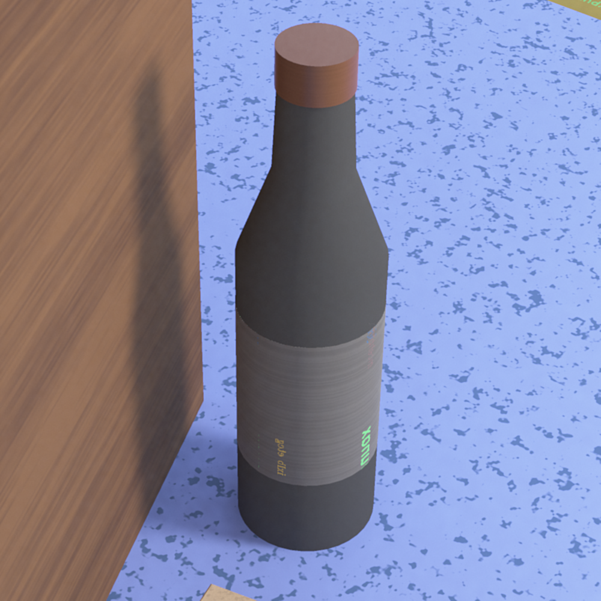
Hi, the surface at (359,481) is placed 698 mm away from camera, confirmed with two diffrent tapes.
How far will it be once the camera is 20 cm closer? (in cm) 49.8 cm
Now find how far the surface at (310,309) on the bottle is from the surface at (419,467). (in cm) 15.3 cm
